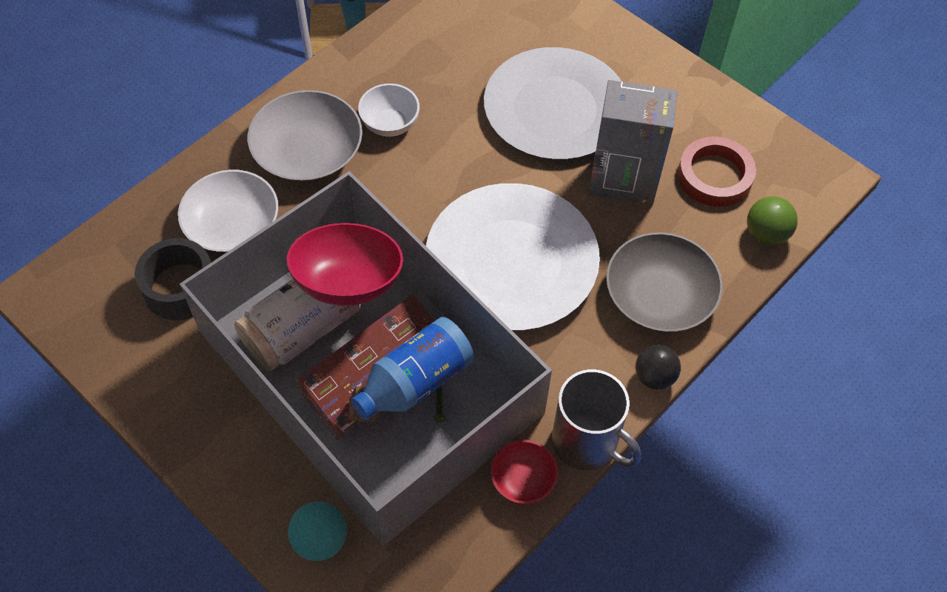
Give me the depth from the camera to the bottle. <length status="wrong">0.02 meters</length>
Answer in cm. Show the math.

Real size ~ 15.4 cm
Opposite edges: (356, 411), (464, 334)
Size in pixels = sqrt((464 - 356)**2 + (411 - 334)**2) = 133 px
Focal length ~ 1100 px
Distance = focal length * real size / size in pixels = 1100 * 15.4 / 133 = 127.4 cm
